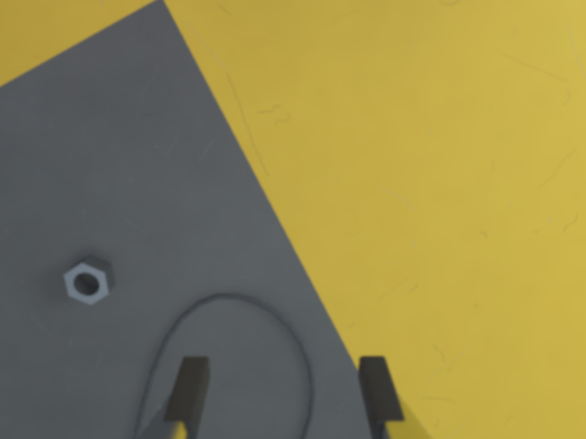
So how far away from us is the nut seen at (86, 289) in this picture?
approx. 0.31 meters
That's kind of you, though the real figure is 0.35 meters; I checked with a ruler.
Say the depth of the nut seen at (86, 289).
0.35 meters
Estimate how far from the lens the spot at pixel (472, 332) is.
approx. 0.37 meters
